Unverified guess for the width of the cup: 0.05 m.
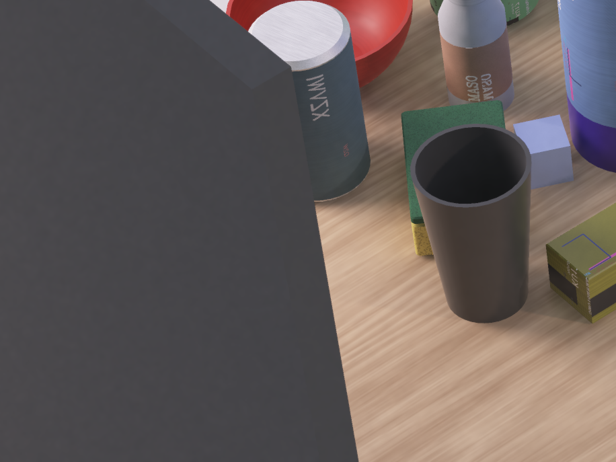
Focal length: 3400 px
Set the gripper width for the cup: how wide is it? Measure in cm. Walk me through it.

Depth ~ 205.4 cm
Edges: (424, 223), (529, 223)
Size in pixels = 529 - 424 = 105 px
Real size = depth * size in pixels / focal length = 205.4 * 105 / 3400 = 6.3 cm
